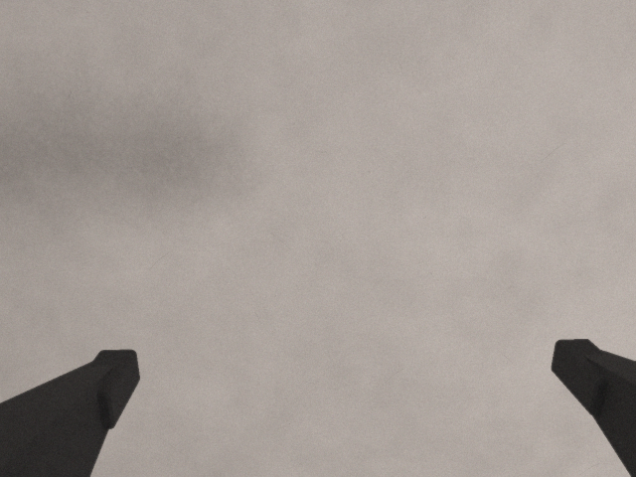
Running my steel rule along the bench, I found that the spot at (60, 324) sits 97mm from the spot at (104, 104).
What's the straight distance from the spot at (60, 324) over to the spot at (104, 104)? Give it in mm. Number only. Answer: 97
